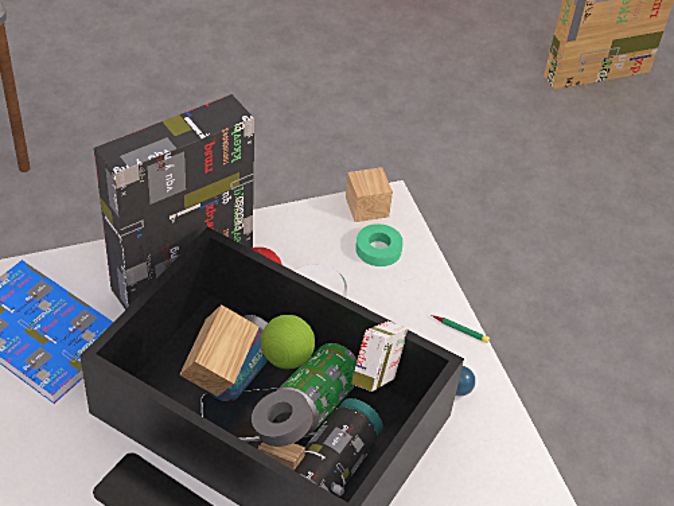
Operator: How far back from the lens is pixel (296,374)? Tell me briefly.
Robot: 4.6 feet, roughly.
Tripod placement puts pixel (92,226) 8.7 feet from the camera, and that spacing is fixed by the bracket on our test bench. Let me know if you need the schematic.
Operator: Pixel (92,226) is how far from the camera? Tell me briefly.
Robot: The depth is 8.7 feet.
